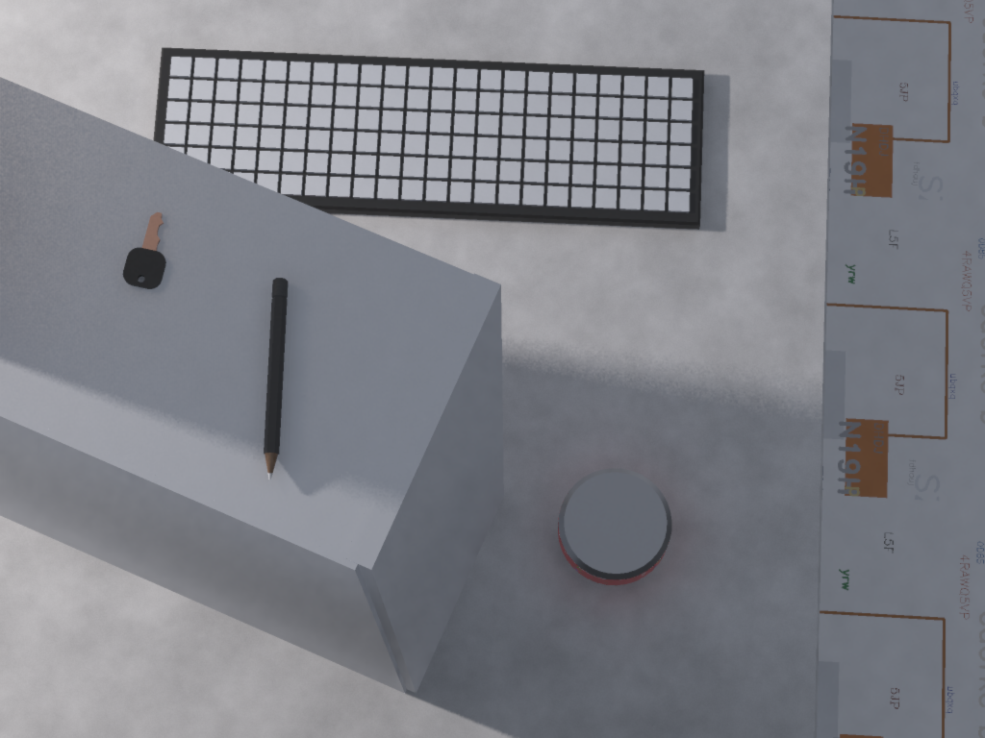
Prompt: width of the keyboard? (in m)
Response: 0.131

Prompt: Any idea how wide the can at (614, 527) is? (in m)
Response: 0.084

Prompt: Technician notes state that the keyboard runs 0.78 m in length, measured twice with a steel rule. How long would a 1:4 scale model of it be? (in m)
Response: 0.195

